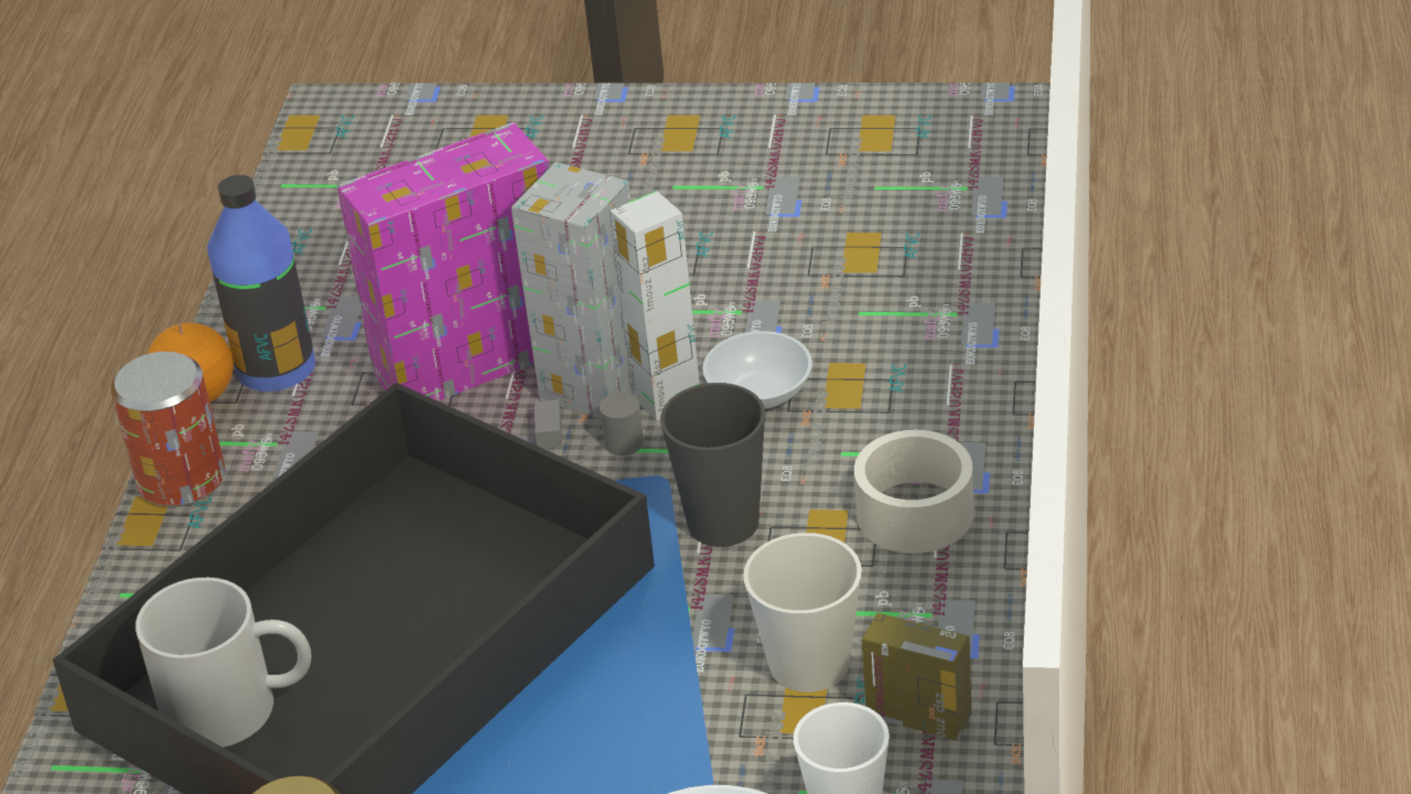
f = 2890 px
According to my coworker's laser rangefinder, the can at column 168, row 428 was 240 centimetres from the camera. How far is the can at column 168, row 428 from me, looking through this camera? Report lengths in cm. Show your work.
Distance = 240.0 cm (as stated)
There's nothing to calculate: the depth is 240.0 cm.
